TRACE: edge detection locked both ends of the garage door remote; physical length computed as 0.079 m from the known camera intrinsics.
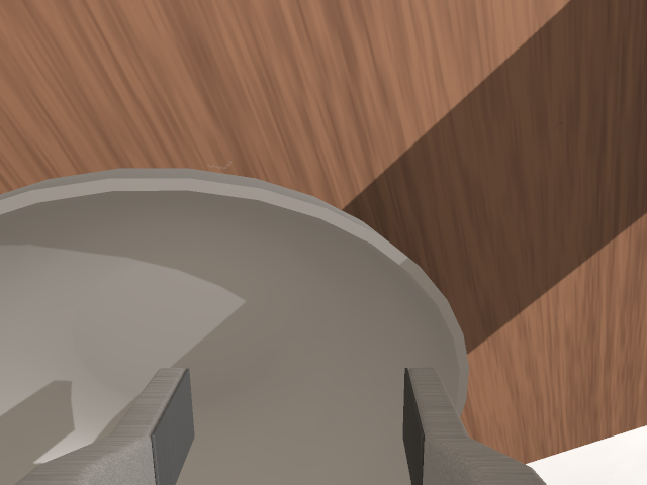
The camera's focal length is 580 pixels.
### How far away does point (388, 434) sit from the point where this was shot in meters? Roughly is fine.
~0.21 m

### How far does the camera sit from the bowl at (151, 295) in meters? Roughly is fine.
~0.19 m

